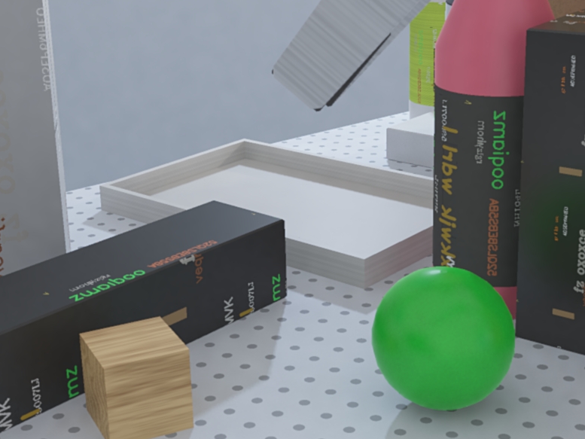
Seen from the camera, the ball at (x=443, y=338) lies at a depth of 37.1 cm.
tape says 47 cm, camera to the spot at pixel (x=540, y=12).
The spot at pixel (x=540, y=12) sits 47 cm from the camera.
